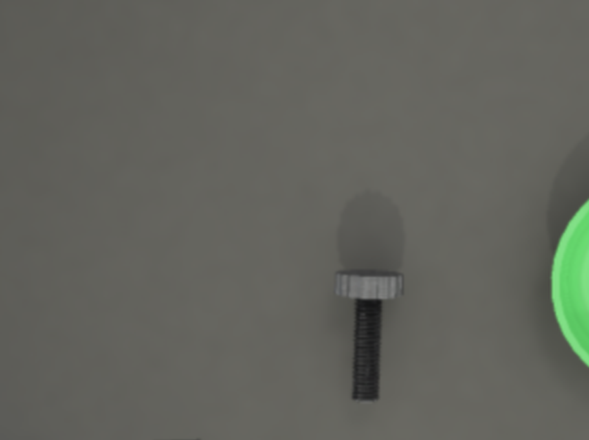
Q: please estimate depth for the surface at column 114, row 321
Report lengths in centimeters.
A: 30.1 centimetres
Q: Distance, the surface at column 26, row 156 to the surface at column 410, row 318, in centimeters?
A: 18.2 centimetres
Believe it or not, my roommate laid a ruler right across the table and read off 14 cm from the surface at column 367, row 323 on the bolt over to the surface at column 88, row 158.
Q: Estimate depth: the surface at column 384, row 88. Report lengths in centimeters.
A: 27.2 centimetres
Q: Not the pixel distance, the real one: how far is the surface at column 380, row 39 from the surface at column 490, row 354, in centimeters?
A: 14.3 centimetres
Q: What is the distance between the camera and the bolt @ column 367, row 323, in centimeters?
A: 25.6 centimetres
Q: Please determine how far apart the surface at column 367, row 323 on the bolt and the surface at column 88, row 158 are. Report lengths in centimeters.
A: 14 centimetres
